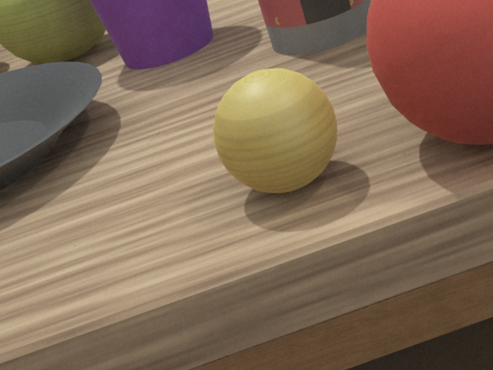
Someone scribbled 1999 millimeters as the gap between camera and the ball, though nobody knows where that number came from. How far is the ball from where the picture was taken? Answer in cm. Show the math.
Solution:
True span ≈ 4.2 cm
Edge pixels: (231, 86), (319, 174)
Span in pixels = √((319 − 231)² + (174 − 86)²) = 124 px
Focal length ≈ 800 px
Depth = focal length × true span / span in pixels = 800 × 4.2 / 124 = 27.1 cm
